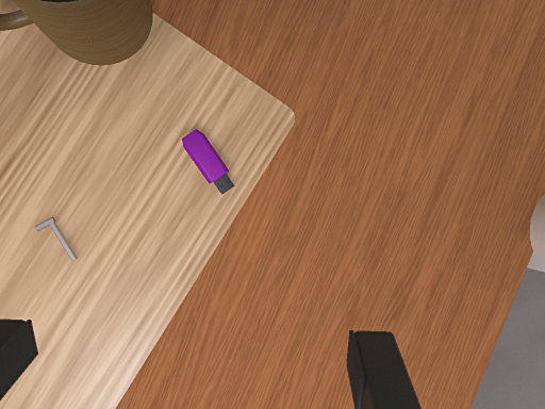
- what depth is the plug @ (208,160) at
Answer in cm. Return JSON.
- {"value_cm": 32}
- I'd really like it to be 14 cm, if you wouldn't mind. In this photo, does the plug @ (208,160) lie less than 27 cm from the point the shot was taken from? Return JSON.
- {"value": false}
